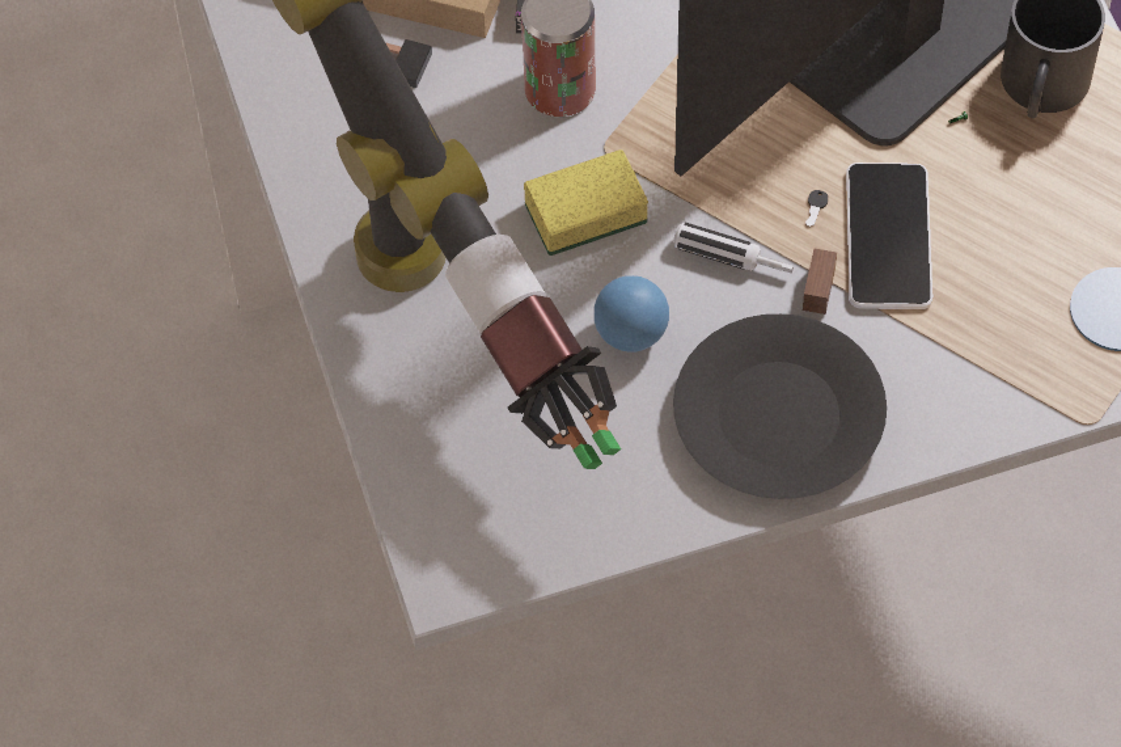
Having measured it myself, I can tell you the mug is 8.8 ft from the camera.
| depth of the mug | 8.8 ft |
